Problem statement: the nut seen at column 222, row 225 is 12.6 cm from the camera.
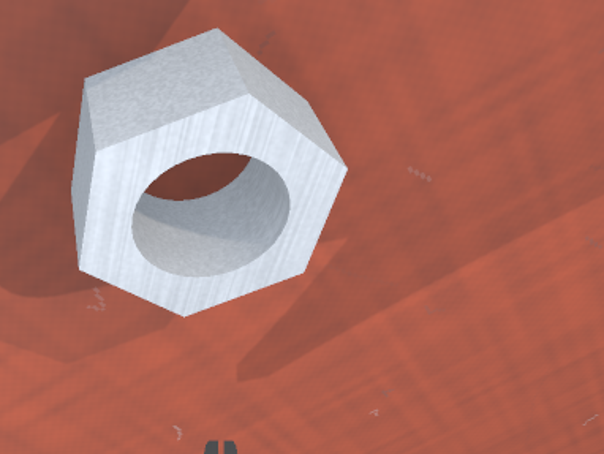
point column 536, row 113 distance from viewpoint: 14.5 cm
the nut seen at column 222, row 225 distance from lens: 12.6 cm
